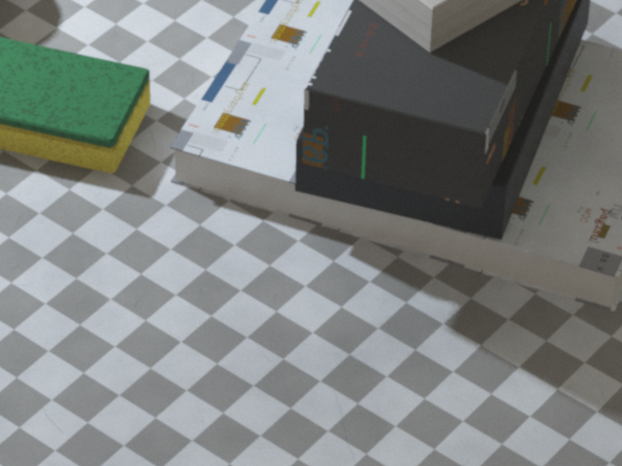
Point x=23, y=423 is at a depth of 1.36 m.
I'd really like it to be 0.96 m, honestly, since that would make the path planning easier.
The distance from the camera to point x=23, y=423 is 1.36 m.
